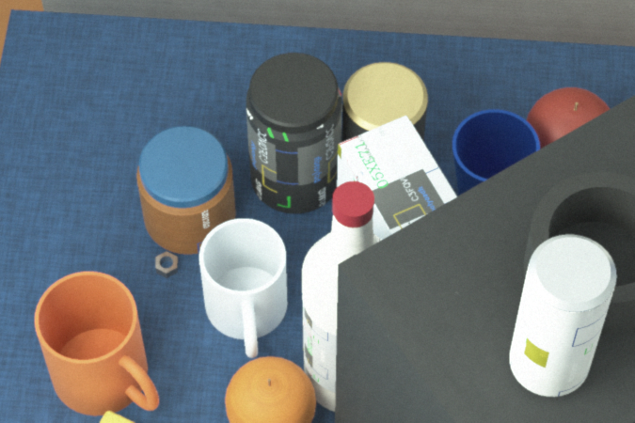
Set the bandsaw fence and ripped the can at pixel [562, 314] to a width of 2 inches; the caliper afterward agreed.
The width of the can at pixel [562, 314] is 2 inches.
